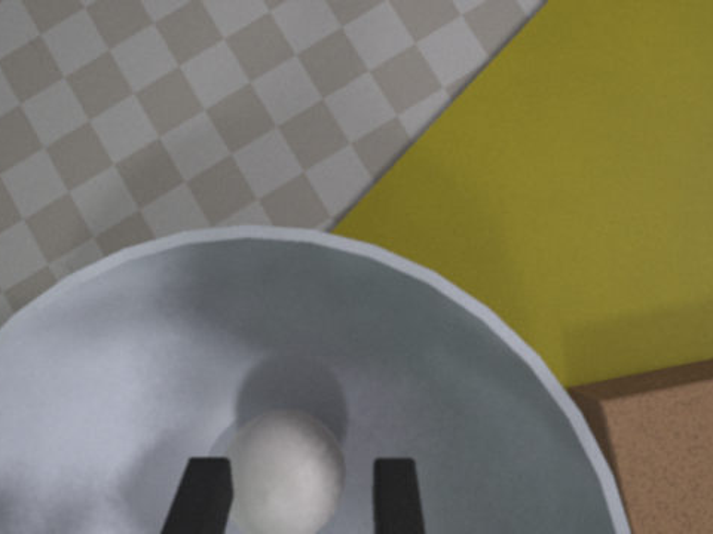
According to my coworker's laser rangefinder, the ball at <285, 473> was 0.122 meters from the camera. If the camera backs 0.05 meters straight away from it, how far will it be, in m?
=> 0.172 meters.
